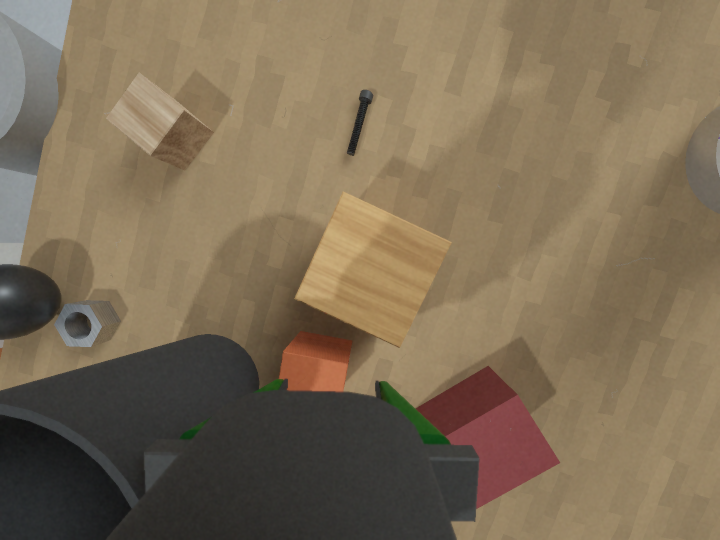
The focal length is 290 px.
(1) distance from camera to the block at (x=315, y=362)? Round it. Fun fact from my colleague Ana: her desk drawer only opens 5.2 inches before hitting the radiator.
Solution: 6 inches.
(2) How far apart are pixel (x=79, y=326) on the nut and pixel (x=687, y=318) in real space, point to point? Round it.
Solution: 15 inches.
